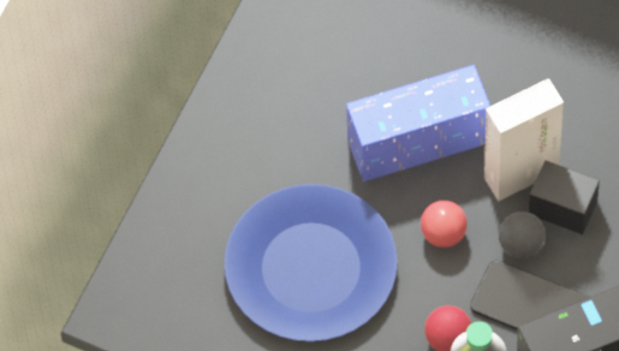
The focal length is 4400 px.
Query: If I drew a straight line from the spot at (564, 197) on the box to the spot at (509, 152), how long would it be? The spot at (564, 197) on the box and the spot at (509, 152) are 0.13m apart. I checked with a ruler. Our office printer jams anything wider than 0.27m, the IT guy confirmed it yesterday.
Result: Straight line: 0.13m.
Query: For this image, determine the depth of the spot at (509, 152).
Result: 6.95m.
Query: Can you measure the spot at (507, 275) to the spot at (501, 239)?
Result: Straight line: 0.06m.
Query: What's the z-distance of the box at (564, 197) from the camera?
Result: Depth: 7.01m.
